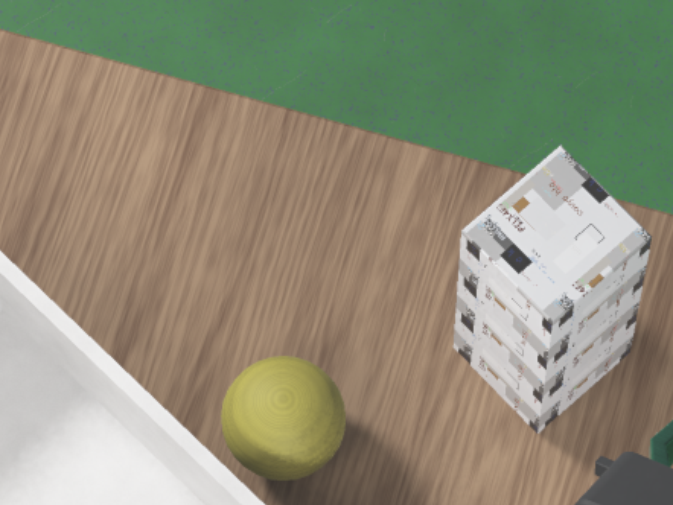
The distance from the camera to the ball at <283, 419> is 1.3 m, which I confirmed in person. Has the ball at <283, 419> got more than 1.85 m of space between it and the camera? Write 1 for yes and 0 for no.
0
